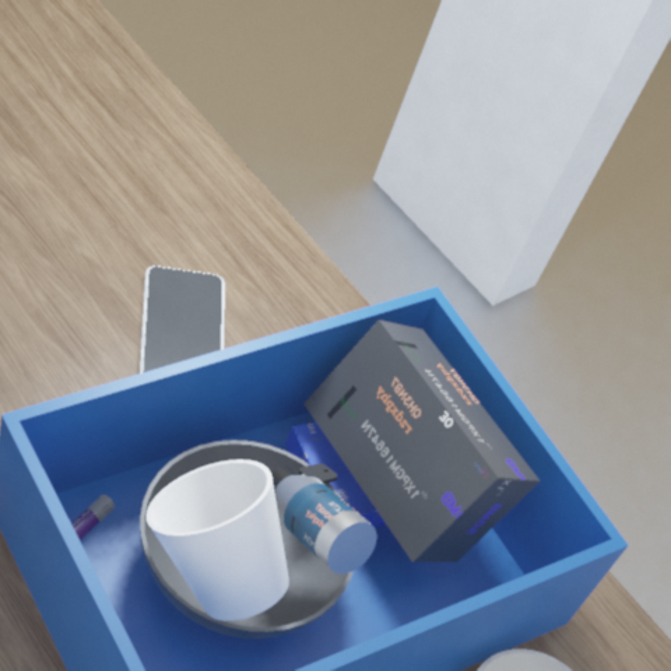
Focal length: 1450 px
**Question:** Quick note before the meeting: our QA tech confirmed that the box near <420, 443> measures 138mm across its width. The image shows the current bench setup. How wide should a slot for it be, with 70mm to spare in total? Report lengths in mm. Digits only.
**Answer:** 208

